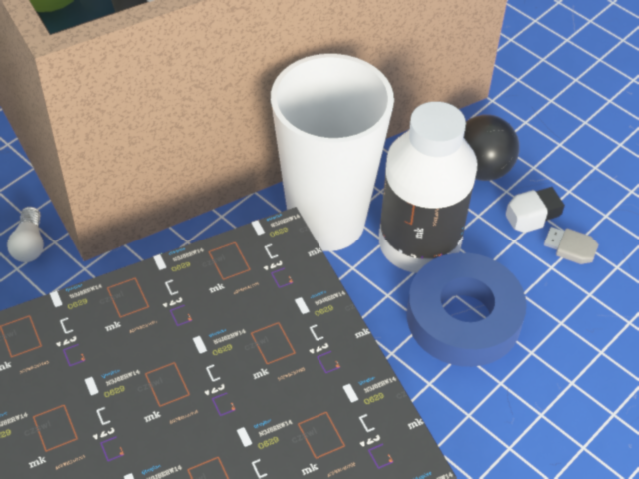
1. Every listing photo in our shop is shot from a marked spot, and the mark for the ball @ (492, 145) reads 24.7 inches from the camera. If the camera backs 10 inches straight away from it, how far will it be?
34.7 inches
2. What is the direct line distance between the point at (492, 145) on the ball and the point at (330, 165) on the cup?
4.6 inches
